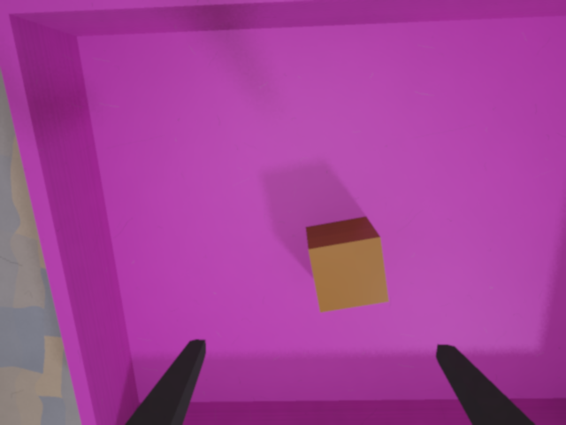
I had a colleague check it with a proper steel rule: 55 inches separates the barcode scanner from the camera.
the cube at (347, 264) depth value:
6 inches.
